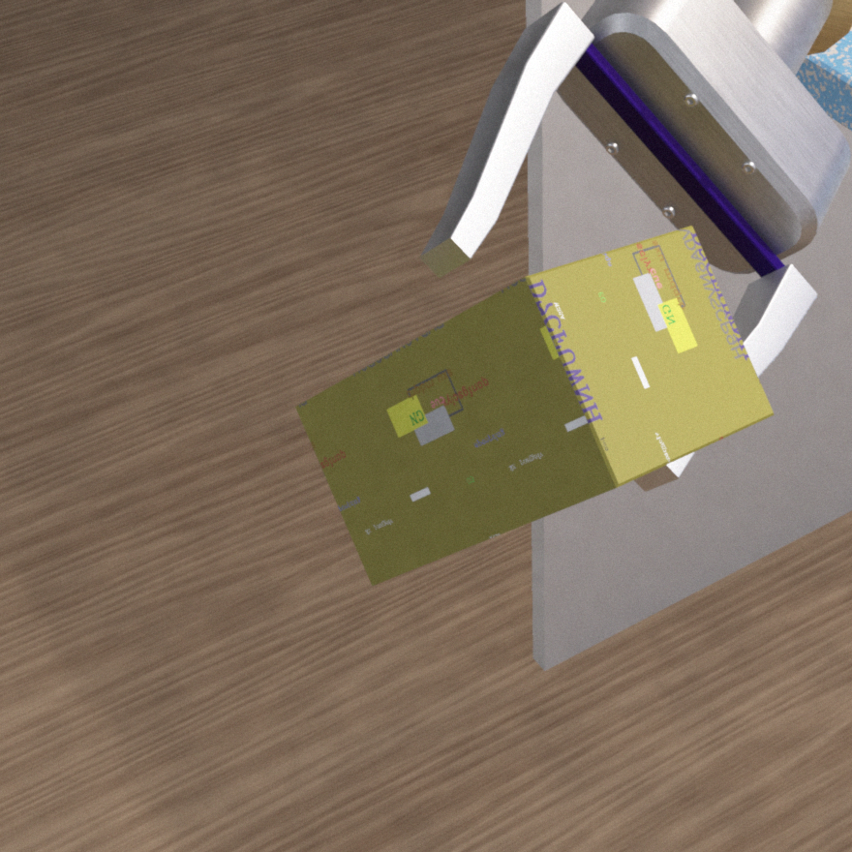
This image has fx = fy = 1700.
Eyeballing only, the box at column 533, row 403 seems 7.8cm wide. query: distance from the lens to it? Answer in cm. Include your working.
Actual size ≈ 6.5 cm
Endpoints: (486, 298), (574, 504)
Apparent size = √((574 − 486)² + (504 − 298)²) = 224 px
Depth = focal length × actual size / apparent size = 1700 × 6.5 / 224 = 49.3 cm
